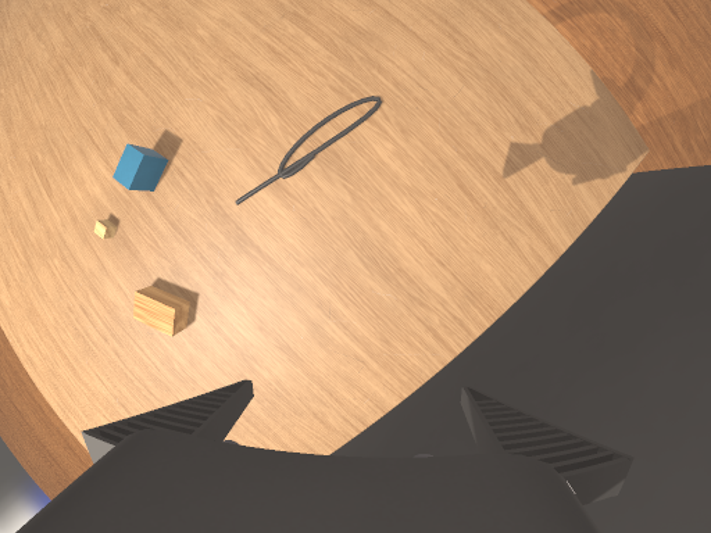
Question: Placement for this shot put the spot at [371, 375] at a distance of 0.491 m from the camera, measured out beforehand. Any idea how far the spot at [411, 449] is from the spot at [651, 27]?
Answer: 2.842 m

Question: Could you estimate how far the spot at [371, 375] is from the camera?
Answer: 0.491 m

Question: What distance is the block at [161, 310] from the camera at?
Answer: 0.455 m

